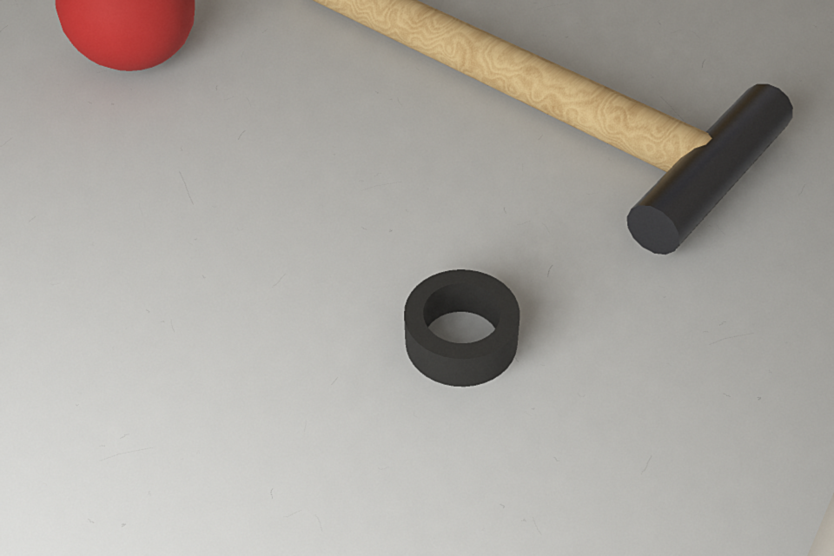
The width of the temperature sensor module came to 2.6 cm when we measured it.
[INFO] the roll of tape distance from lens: 43.5 cm
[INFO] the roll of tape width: 4.6 cm
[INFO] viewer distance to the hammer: 49.6 cm
